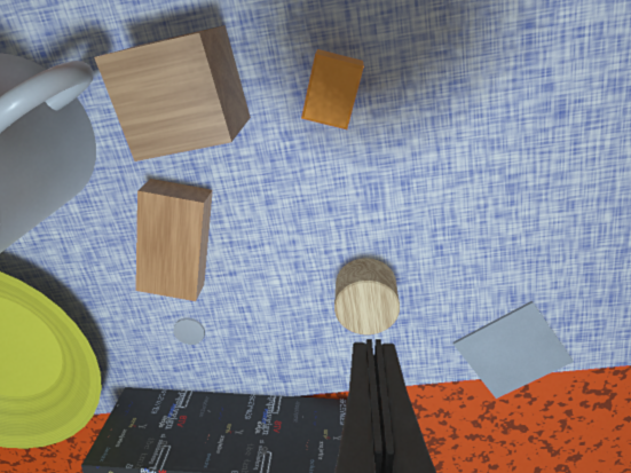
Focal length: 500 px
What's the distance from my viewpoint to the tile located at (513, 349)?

The depth is 31.7 cm.

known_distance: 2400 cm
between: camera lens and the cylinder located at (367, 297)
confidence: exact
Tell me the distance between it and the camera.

2400 cm can't be right. It looks like about 27.7 cm.

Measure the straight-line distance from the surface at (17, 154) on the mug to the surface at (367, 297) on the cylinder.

That's roughly 18.2 cm.

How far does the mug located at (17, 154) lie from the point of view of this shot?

It's 21.2 cm away.

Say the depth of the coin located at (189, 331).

The camera is 32.7 cm from the coin located at (189, 331).

